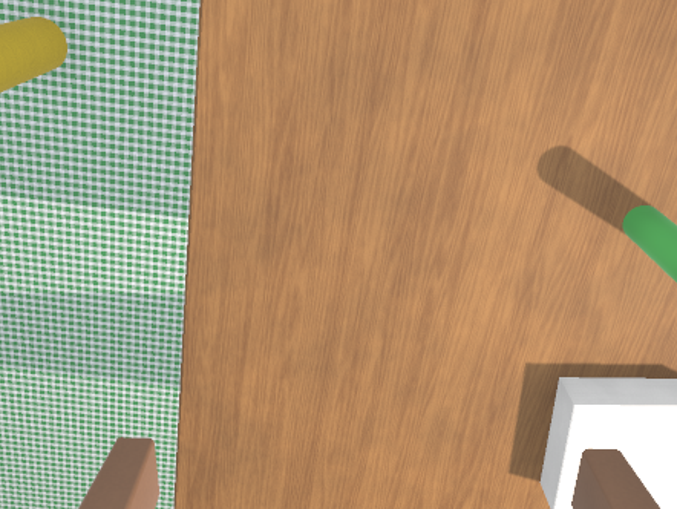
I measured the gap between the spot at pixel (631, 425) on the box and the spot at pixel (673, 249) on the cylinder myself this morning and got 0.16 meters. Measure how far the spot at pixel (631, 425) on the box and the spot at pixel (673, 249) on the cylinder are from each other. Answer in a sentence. It comes to 0.16 meters.
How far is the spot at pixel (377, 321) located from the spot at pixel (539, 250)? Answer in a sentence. I get 0.128 meters.
